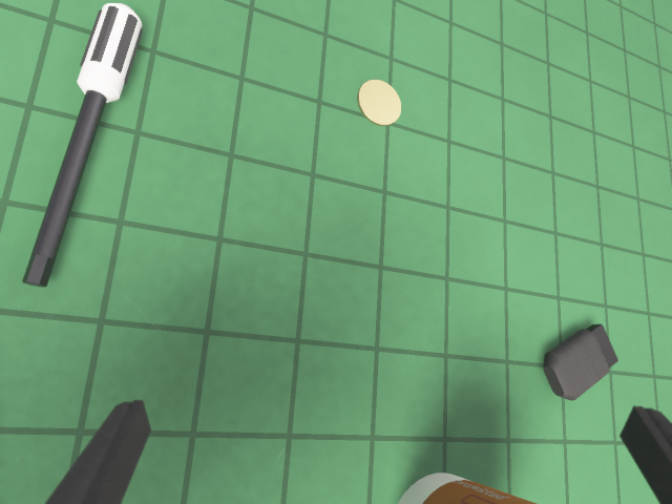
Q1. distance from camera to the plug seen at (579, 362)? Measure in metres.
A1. 0.25m

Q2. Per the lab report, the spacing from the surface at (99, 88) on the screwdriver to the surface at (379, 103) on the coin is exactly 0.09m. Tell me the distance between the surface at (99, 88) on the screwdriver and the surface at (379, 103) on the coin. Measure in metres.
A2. 0.09m

